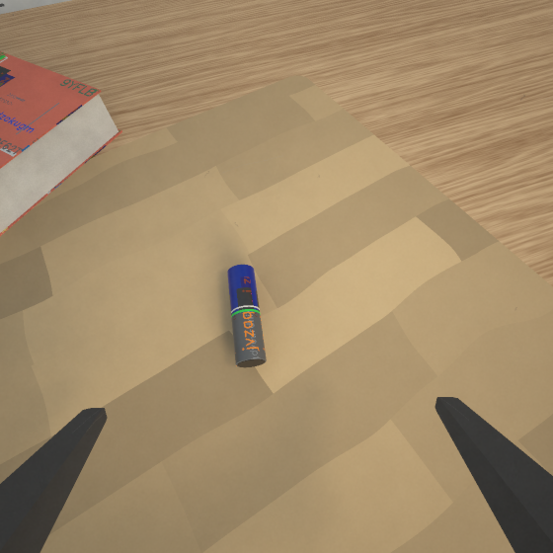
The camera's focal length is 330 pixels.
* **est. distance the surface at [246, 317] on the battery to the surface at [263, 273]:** 3.5 cm
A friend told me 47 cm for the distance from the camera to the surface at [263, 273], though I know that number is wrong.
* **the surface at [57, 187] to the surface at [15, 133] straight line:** 3.6 cm
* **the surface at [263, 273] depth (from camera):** 18.3 cm
